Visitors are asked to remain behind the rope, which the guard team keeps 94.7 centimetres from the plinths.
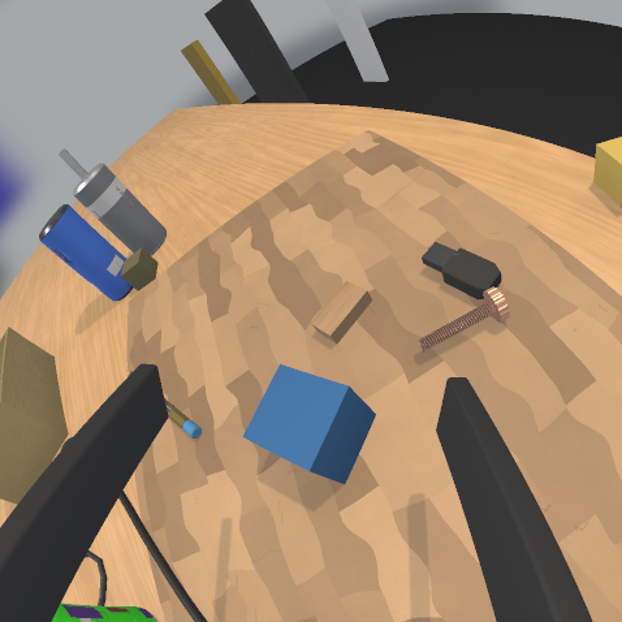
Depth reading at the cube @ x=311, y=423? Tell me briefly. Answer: Its depth is about 15.2 centimetres.
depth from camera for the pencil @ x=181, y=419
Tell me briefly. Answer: Its depth is about 23.4 centimetres.
